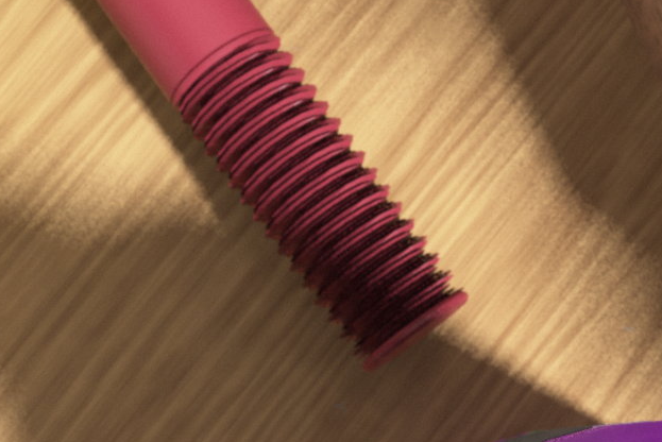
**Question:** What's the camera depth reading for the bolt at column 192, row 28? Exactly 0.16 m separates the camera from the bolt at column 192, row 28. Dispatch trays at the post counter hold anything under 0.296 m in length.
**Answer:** Based on your figure, 0.16 m.

